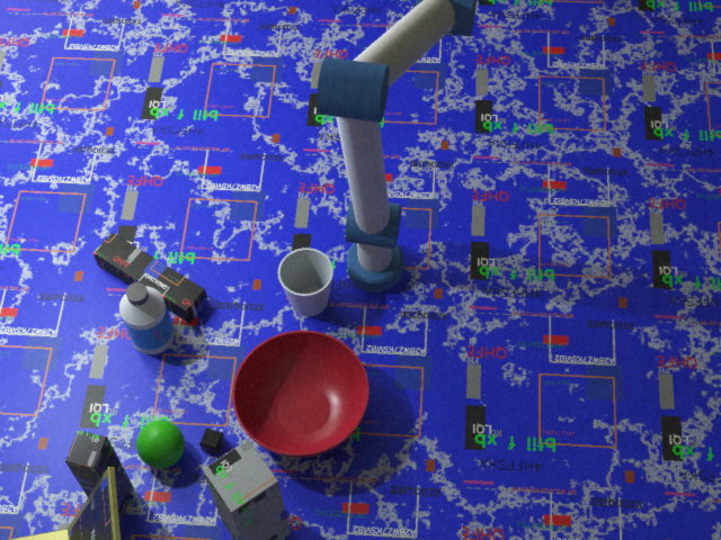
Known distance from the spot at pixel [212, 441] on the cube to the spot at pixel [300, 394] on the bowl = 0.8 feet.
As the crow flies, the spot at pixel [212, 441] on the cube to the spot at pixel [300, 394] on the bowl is 0.8 feet.
